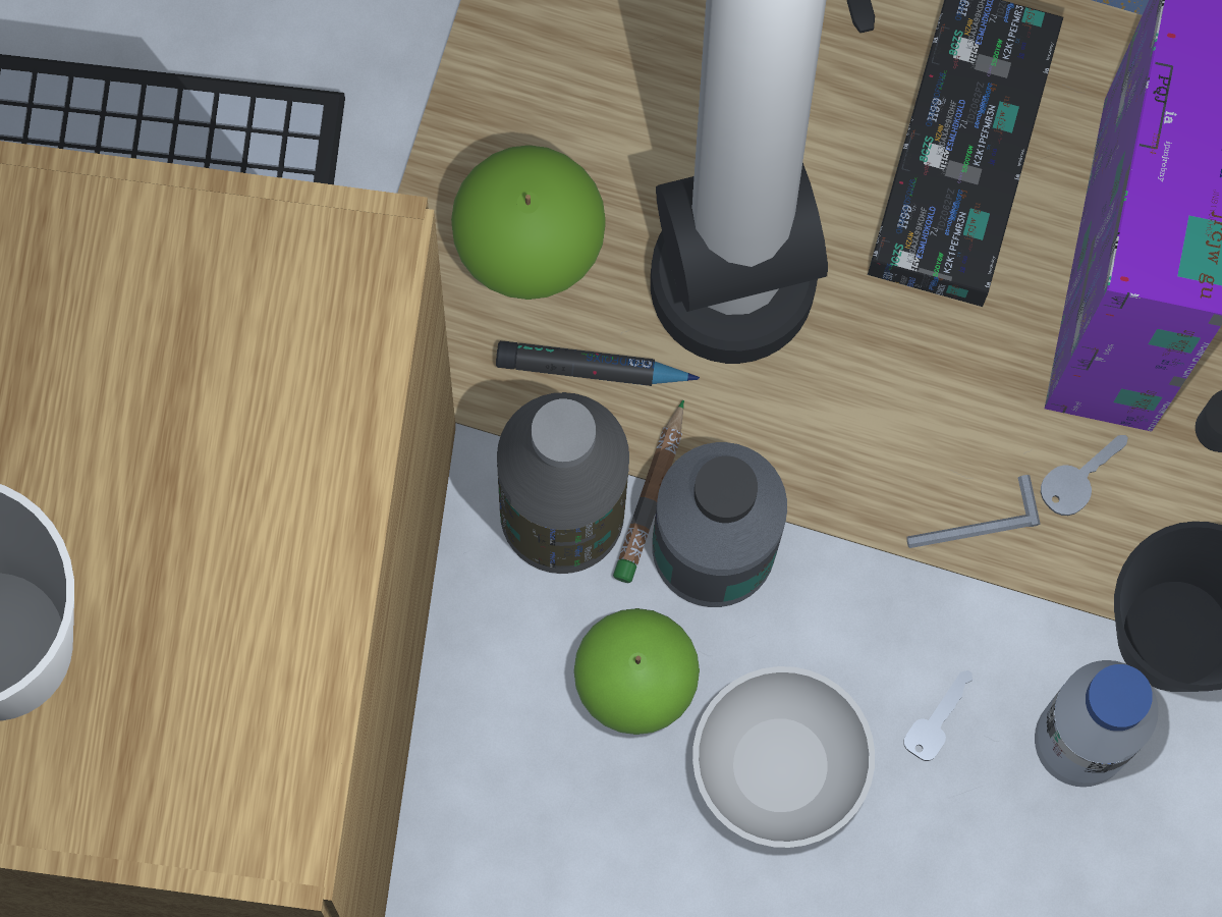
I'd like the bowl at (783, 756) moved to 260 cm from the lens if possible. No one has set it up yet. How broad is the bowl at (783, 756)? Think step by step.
Distance from the camera ~ 198.5 cm
Edge pixels: (692, 757), (874, 757)
Apparent size = 874 - 692 = 182 px
Focal length ~ 4000 px
Physical size = distance from the camera * apparent size / focal length = 198.5 * 182 / 4000 = 9.0 cm
